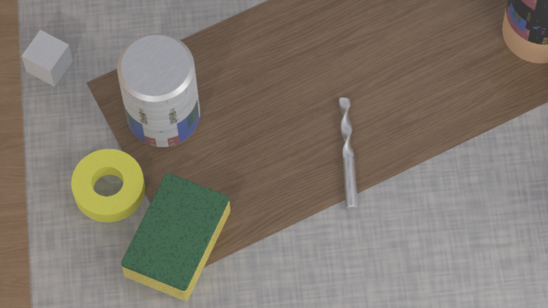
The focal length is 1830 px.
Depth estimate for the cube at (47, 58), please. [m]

1.85m.

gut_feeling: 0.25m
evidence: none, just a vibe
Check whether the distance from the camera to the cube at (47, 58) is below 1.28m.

Nope.

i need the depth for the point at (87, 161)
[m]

1.82m.

